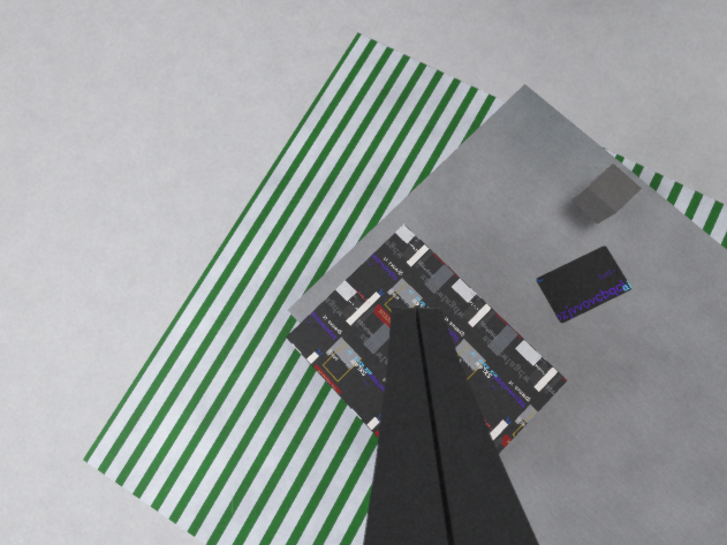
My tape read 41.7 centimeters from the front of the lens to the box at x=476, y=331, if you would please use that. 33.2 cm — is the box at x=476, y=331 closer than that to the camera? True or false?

False

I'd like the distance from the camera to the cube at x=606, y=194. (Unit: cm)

The camera is 50.2 cm from the cube at x=606, y=194.

